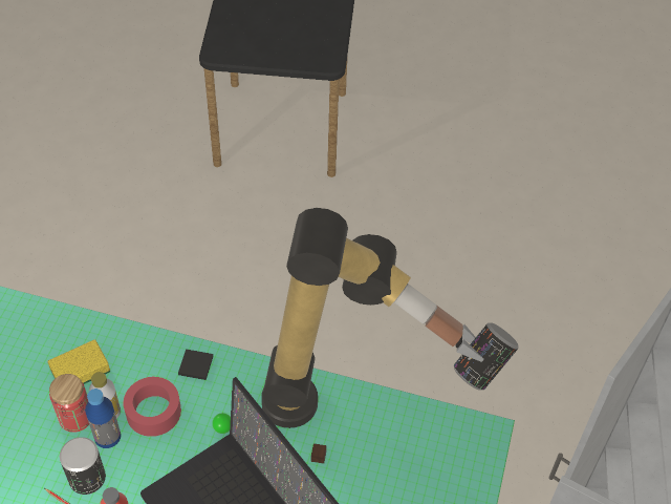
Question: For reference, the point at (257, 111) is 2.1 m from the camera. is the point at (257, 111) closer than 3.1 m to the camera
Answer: Yes.

